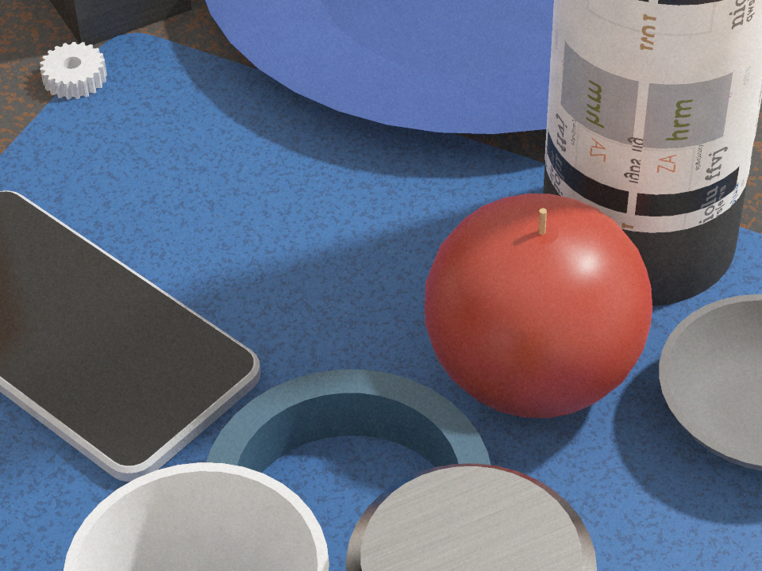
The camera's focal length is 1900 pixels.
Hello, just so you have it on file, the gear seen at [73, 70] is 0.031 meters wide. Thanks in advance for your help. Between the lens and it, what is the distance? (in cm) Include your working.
Physical span: about 3.1 cm (your figure)
Opposite edges: (41, 76), (105, 65)
Span in the image = sqrt((105 - 41)^2 + (76 - 65)^2) = 65 px
Distance = focal length * physical span / span in the image = 1900 * 3.1 / 65 = 90.6 cm
